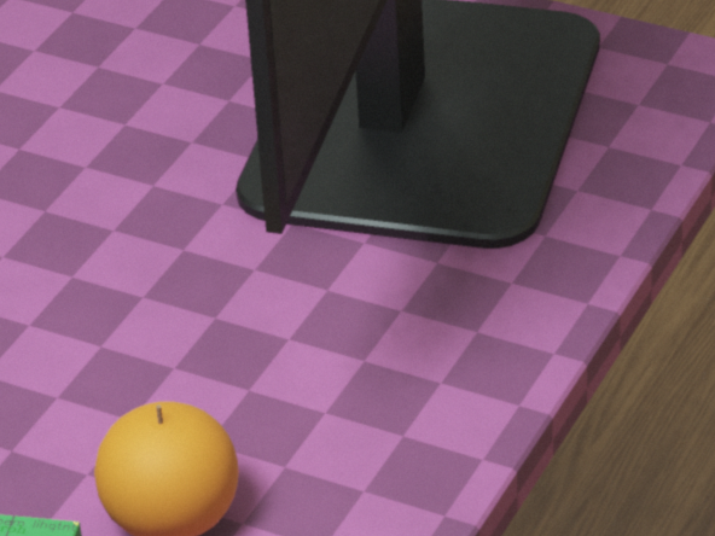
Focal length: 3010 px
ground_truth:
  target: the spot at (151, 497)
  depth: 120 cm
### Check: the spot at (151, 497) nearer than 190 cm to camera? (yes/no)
yes

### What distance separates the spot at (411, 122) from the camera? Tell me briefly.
Depth: 144 cm.

